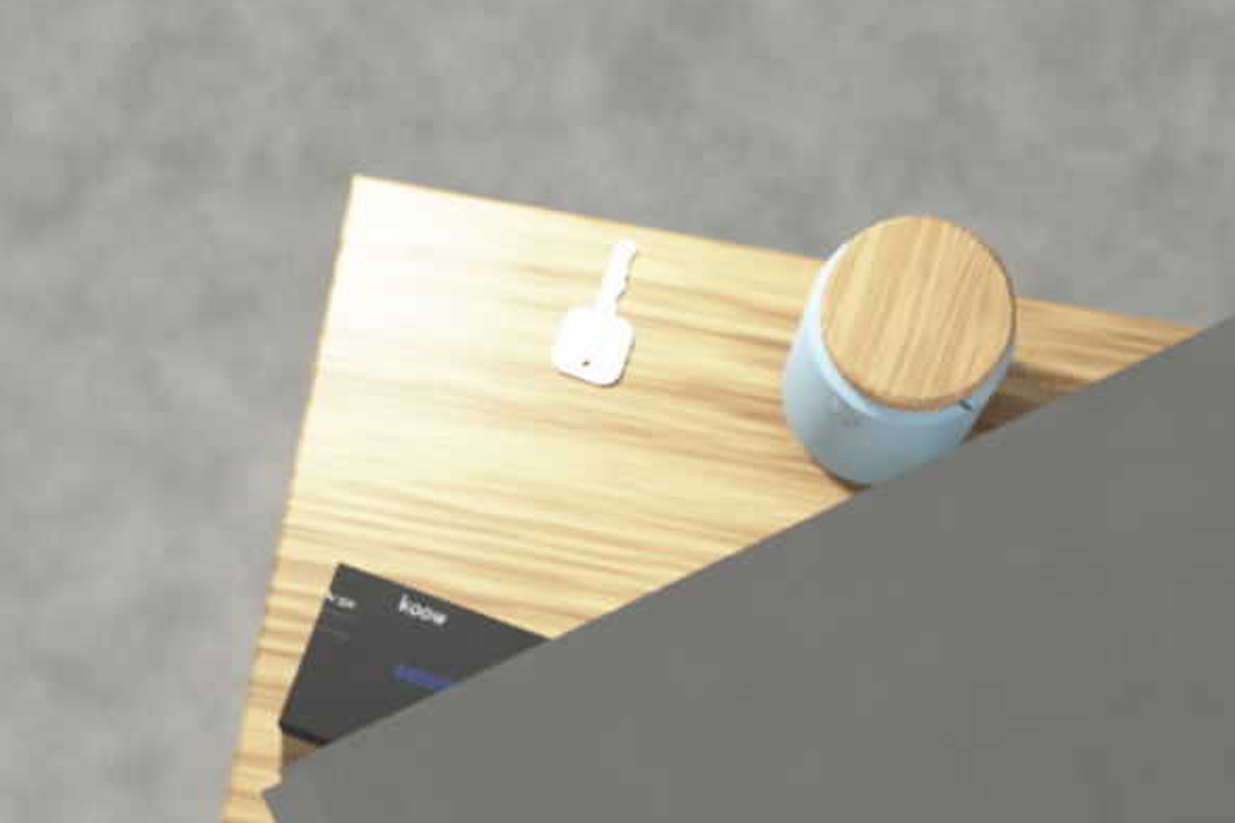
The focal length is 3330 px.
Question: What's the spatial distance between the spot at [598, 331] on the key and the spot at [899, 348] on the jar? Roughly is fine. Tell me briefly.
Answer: Just about 17 centimeters.

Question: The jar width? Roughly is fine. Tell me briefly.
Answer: Roughly 7 centimeters.

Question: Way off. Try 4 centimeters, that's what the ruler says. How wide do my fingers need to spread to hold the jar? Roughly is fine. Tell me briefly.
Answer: It's 4 centimeters, as stated.

